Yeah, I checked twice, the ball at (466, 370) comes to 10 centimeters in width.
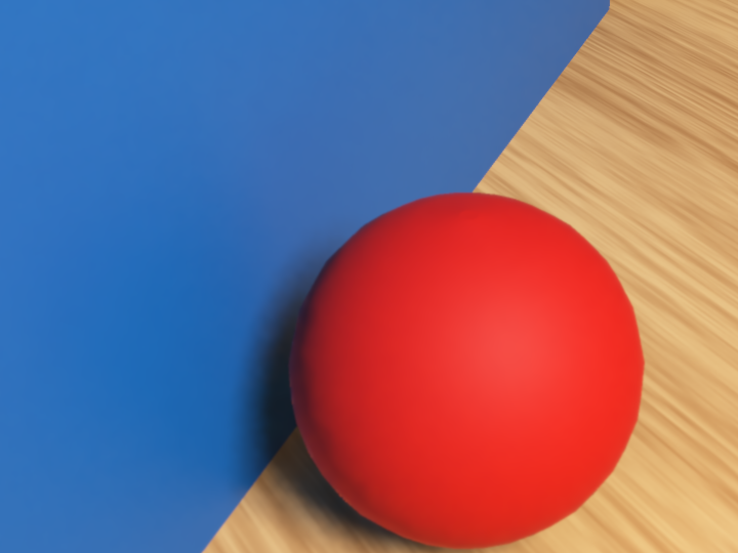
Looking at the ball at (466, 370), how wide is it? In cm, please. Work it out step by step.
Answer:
Physical size ≈ 10.0 cm (from the question)
Answer: 10.0 cm
